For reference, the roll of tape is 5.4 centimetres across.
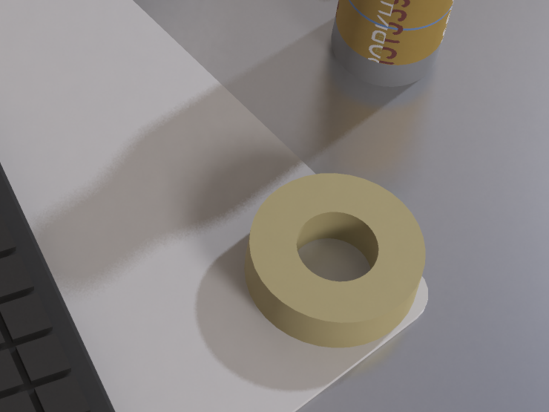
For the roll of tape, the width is 5.4 centimetres.
